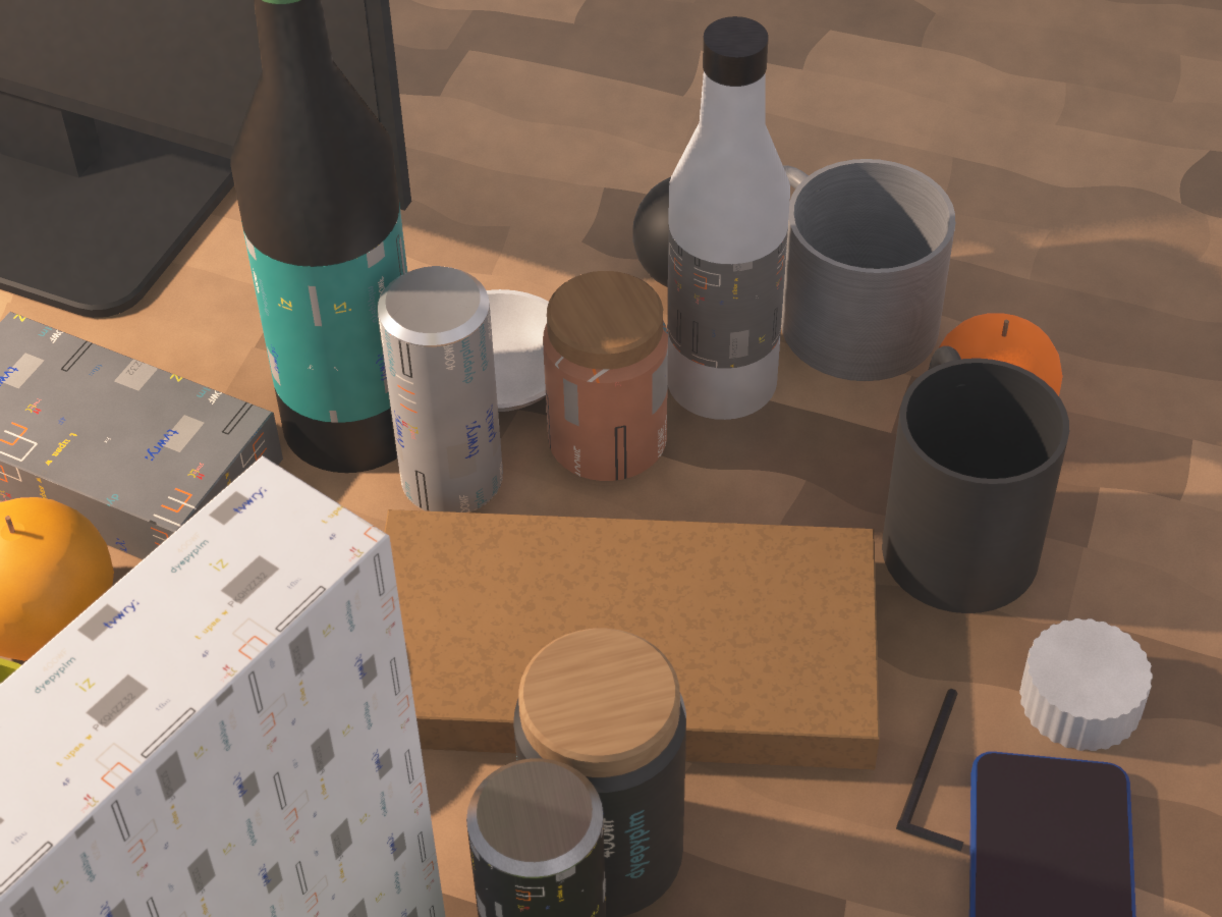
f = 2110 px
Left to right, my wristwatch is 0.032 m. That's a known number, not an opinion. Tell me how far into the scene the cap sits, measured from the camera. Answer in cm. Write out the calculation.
Real size ~ 5.7 cm
Endpoints: (1024, 669), (1146, 699)
Size in the image = sqrt((1146 - 1024)**2 + (699 - 669)**2) = 126 px
Distance = focal length * real size / size in the image = 2110 * 5.7 / 126 = 95.5 cm
